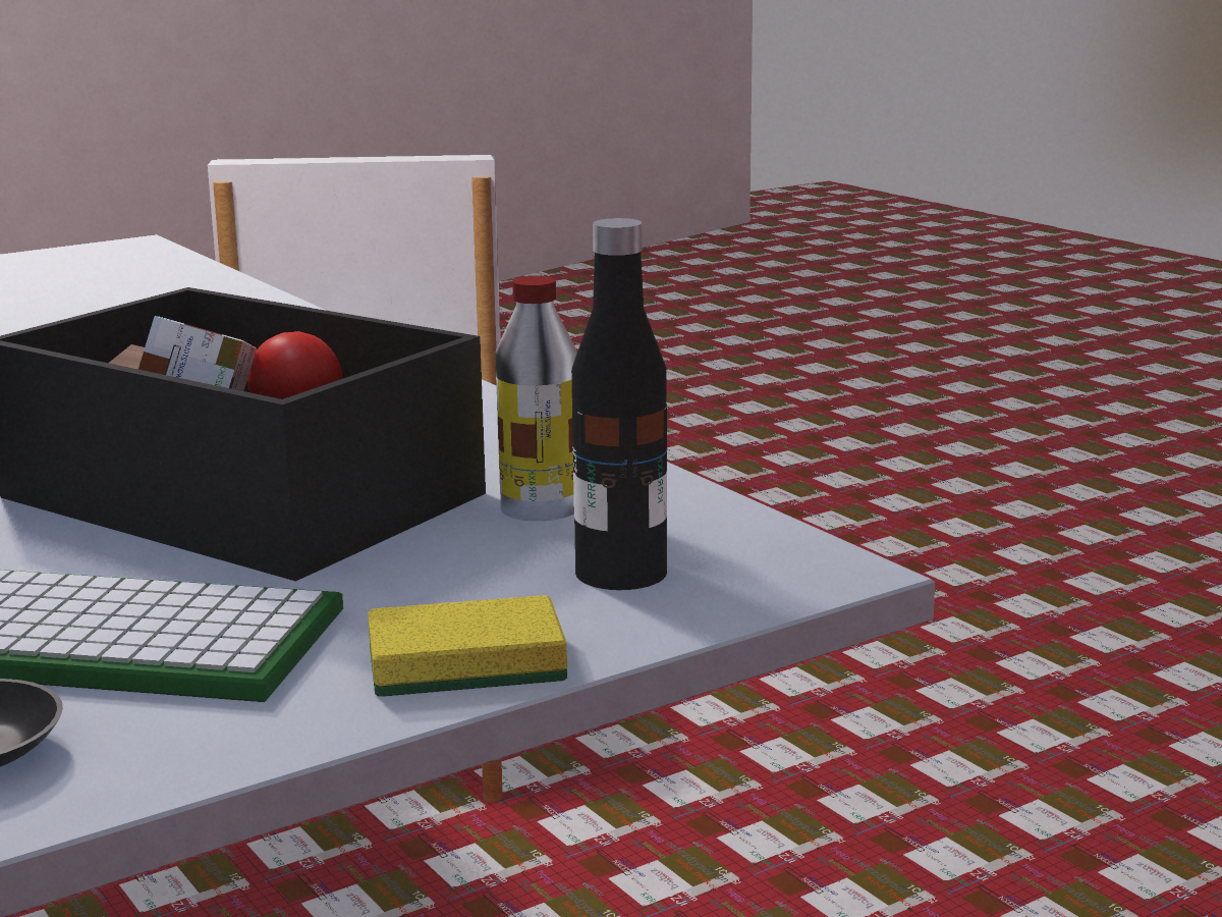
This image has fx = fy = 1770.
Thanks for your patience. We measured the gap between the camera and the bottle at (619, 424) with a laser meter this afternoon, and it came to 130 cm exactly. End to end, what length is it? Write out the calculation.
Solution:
Distance from the camera ≈ 130.0 cm (given)
Opposite edges: (619, 218), (619, 589)
Size in the image = 589 − 218 = 371 px
Actual size = distance from the camera × size in the image / focal length = 130.0 × 371 / 1770 = 27.2 cm
